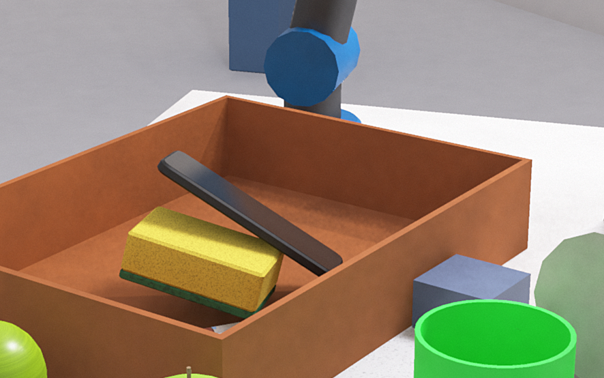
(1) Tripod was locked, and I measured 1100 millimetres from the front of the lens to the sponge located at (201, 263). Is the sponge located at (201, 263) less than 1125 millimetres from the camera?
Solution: yes
